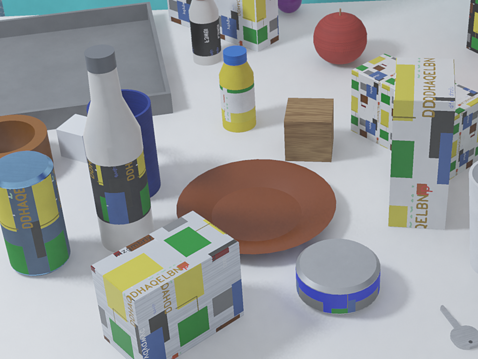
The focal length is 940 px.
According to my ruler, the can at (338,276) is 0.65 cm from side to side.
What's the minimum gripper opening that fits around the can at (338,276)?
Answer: About 8.3 cm, going by the photo. Is 0.65 cm a typo?
